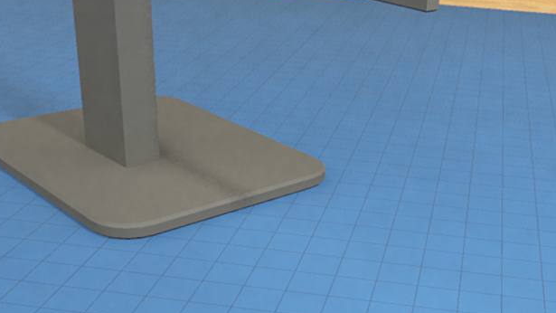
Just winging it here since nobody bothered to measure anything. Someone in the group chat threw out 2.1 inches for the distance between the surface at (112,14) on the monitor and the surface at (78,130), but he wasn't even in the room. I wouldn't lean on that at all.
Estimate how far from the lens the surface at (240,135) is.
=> Approximately 25 inches.
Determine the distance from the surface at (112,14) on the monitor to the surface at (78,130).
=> Approximately 5.1 inches.
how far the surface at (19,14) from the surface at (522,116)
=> Approximately 25 inches.
